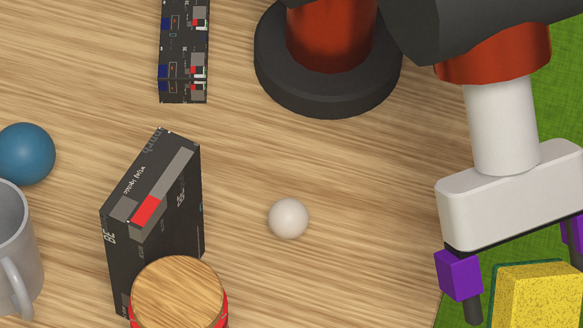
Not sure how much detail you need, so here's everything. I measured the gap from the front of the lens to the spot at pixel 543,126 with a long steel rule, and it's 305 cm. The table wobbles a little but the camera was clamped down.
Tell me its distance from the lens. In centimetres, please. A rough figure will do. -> 305
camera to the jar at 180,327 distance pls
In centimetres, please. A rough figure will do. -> 141
